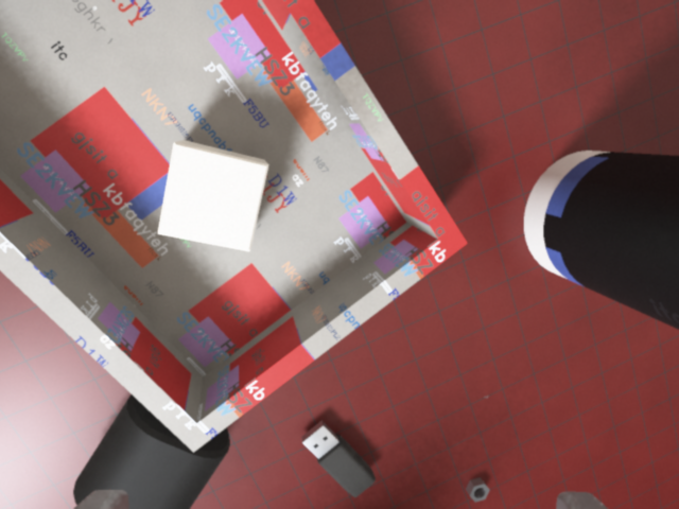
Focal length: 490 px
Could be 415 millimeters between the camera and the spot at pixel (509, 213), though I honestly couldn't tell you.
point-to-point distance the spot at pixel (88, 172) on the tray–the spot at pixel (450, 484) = 218 millimeters.
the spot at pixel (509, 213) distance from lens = 216 millimeters.
